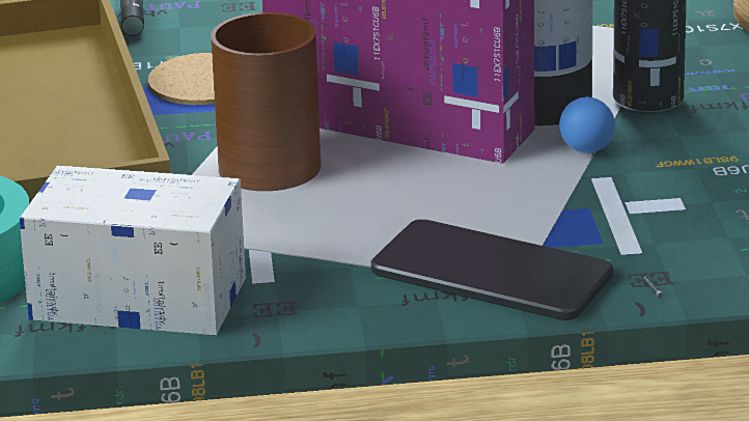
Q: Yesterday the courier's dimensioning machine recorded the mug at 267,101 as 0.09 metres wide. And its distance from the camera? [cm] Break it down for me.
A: Actual size ≈ 9.0 cm (given)
Edges: (214, 104), (318, 99)
Apparent size = sqrt((318 - 214)^2 + (104 - 99)^2) = 104 px
Focal length ≈ 2410 px
Depth = focal length * actual size / apparent size = 2410 * 9.0 / 104 = 208.6 cm
